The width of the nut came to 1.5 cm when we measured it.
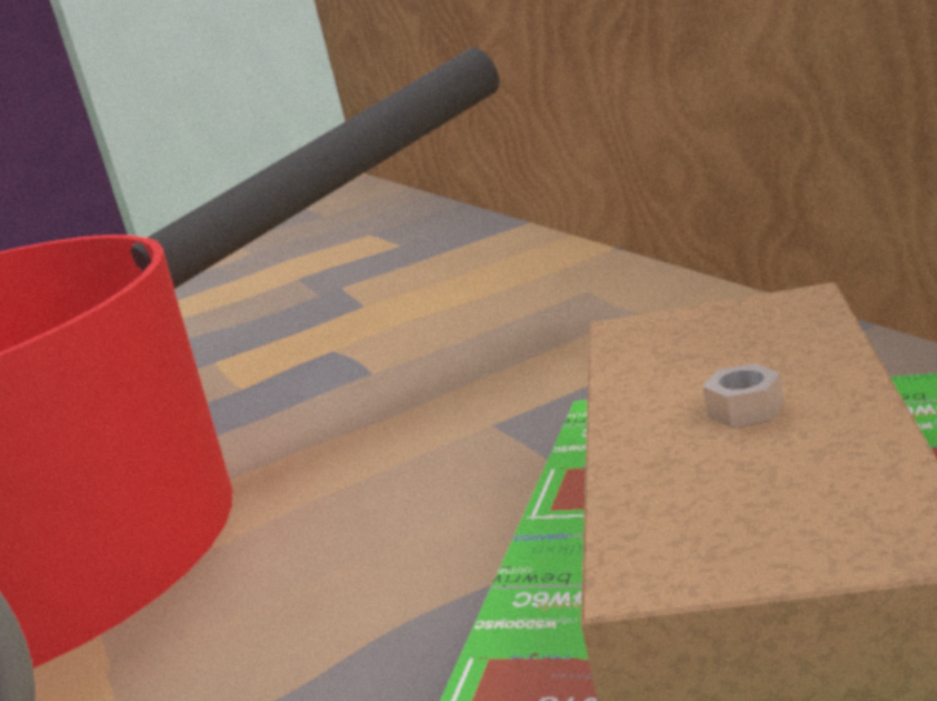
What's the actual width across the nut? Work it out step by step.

Real size ≈ 1.5 cm (from the question)
Answer: 1.5 cm
